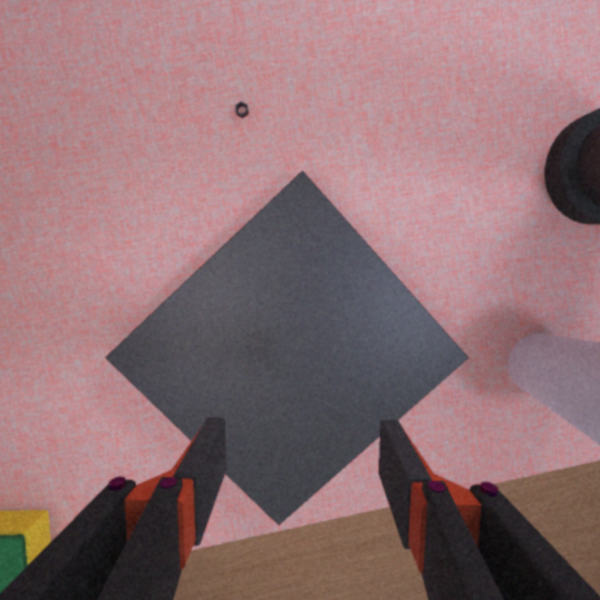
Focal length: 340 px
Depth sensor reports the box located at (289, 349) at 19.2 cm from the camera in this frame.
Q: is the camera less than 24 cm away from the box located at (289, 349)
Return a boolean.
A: true
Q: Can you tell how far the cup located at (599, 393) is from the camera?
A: It's 15 cm away.
